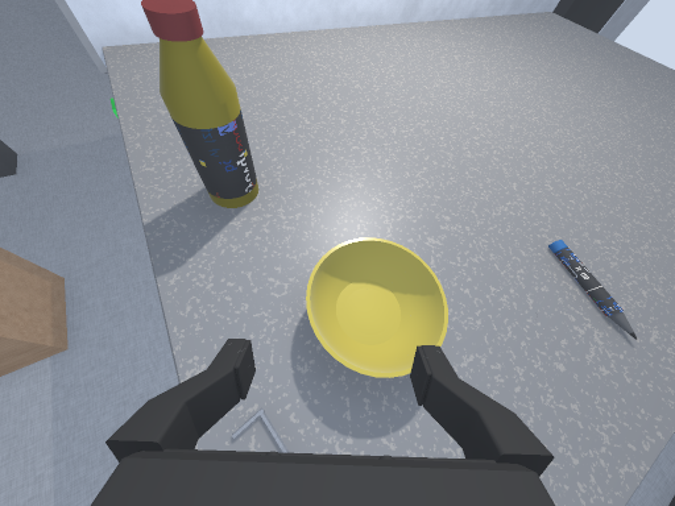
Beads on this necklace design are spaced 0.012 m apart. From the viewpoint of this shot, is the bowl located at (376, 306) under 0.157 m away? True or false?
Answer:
False.
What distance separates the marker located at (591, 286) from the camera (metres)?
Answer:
0.255
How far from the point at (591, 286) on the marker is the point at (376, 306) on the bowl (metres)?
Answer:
0.233
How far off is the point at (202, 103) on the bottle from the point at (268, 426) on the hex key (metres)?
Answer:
0.235
